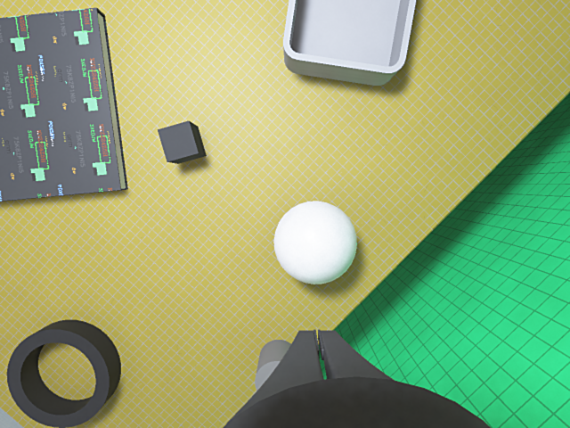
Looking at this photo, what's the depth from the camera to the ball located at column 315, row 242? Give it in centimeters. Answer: It's about 26.8 centimetres away.
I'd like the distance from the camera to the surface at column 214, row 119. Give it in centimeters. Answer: Roughly 33.3 centimetres.
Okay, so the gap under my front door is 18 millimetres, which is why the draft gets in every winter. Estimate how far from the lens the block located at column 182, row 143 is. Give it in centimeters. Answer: Depth: 30.6 centimetres.
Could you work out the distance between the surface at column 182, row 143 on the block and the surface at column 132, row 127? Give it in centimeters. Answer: roughly 6.9 centimetres
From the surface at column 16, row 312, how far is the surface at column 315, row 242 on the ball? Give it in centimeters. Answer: Around 33 centimetres.
